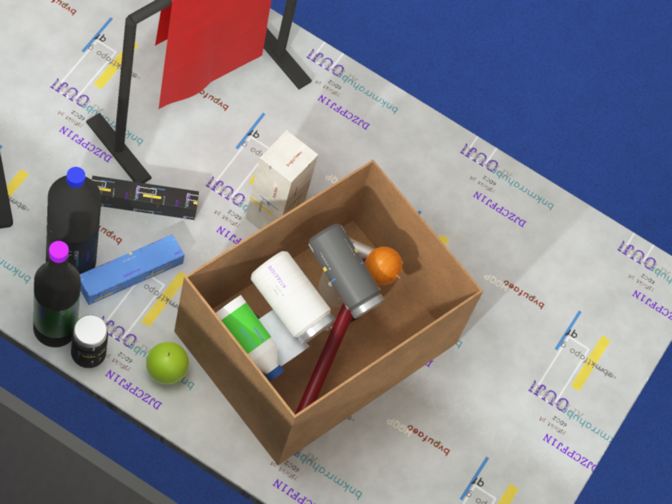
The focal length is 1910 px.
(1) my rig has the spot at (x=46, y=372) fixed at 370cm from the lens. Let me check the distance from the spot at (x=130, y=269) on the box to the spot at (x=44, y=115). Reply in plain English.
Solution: It comes to 32cm.
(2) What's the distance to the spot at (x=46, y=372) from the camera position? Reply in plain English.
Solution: The stated value is 370cm.
